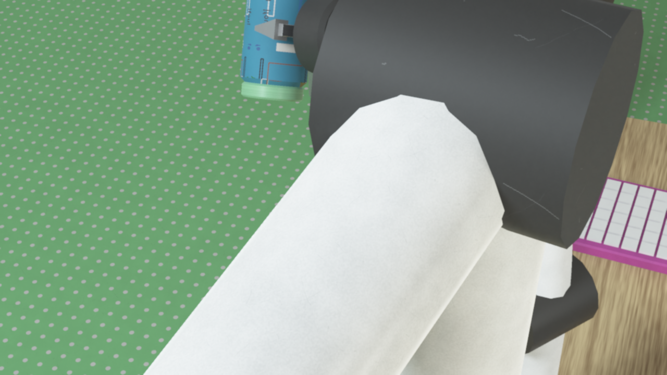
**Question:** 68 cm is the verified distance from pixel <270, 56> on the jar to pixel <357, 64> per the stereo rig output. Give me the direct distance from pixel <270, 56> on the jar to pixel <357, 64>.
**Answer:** 68 cm

